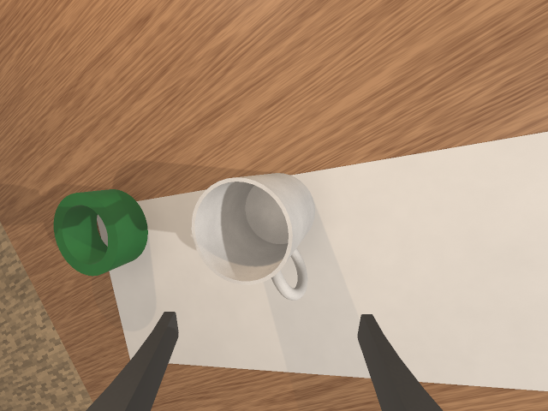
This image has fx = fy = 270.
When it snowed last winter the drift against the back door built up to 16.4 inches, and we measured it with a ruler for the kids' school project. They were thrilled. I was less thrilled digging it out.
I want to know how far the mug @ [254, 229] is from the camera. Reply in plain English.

The camera sees the mug @ [254, 229] at a depth of 12.2 inches.

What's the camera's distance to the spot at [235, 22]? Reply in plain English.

Relative to the camera, the spot at [235, 22] sits at a depth of 11.3 inches.

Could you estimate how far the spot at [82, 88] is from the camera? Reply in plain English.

The distance from the camera to the spot at [82, 88] is 14.2 inches.

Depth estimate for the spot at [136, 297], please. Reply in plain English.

The spot at [136, 297] is at a depth of 15.2 inches.

